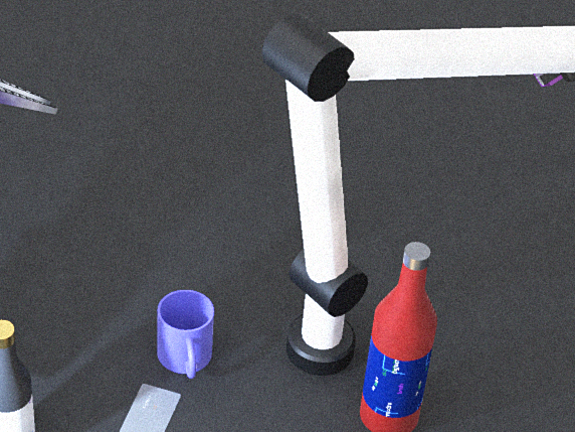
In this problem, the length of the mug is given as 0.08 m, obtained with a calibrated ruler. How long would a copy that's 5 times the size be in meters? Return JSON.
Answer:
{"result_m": 0.4}
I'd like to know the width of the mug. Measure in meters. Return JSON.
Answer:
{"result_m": 0.05}
